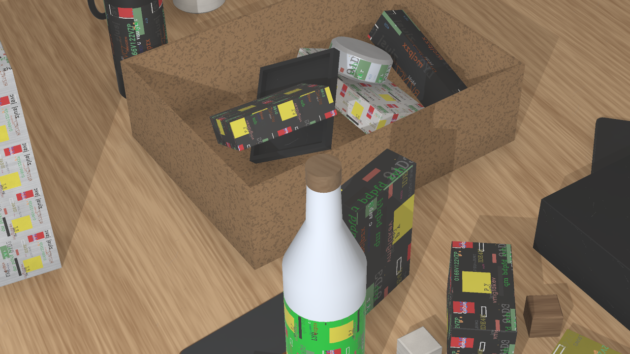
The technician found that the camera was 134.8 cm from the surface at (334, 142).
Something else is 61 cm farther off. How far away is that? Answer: 195.8 cm
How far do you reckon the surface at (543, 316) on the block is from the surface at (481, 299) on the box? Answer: 8.7 cm
